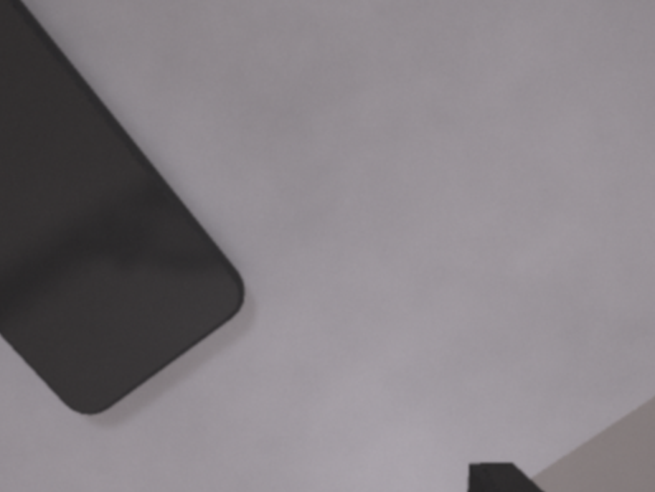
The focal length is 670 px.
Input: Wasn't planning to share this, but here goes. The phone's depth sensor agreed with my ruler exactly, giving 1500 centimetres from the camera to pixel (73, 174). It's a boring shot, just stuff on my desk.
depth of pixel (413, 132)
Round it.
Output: 23 centimetres
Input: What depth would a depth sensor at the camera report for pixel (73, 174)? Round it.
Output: I think there's been a mix-up: it looks like 21 centimetres, not 1500 centimetres.
